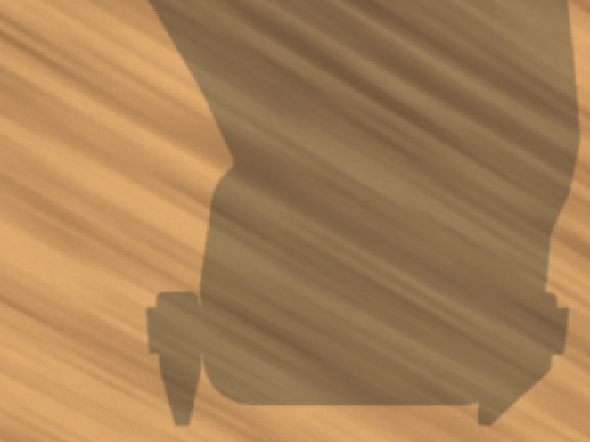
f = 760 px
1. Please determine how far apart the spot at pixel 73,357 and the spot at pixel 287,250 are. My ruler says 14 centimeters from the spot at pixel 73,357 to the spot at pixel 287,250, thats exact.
No need to estimate: it's 14 centimeters.
